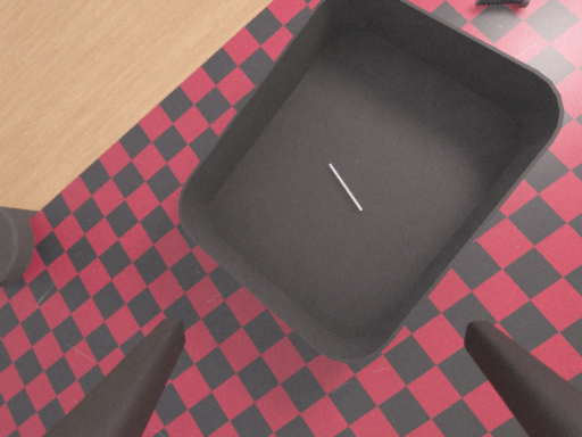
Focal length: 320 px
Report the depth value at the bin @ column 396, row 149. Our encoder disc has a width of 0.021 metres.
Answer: Estimated at 0.279 metres.
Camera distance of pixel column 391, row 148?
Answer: Pixel column 391, row 148 sits about 0.28 metres away.
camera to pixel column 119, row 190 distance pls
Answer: That's 0.337 metres.
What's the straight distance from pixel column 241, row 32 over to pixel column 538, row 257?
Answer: ~0.336 metres
